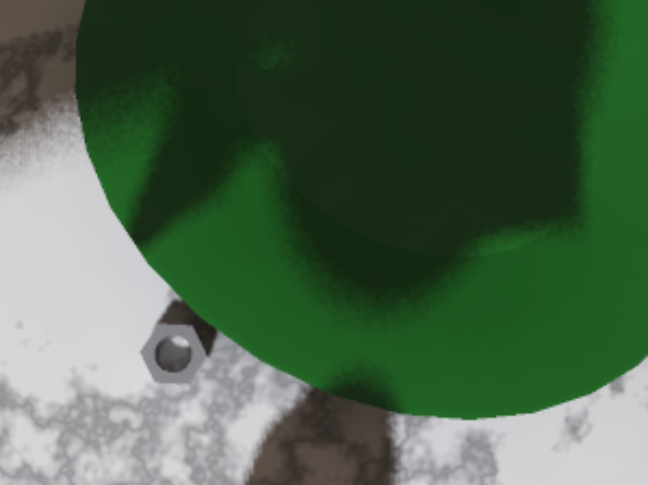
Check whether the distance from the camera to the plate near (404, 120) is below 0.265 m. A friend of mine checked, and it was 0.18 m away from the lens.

Yes

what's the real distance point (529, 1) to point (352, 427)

About 0.153 m

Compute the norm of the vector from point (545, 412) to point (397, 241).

About 0.064 m

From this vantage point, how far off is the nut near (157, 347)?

About 0.152 m

